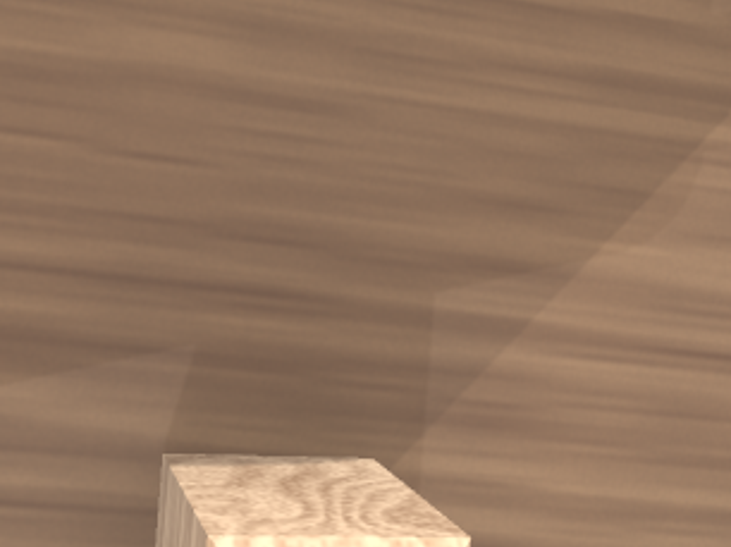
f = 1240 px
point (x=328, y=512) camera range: 128 mm
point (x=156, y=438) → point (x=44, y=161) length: 36 mm
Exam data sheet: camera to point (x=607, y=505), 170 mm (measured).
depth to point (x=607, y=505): 170 mm
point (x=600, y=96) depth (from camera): 165 mm
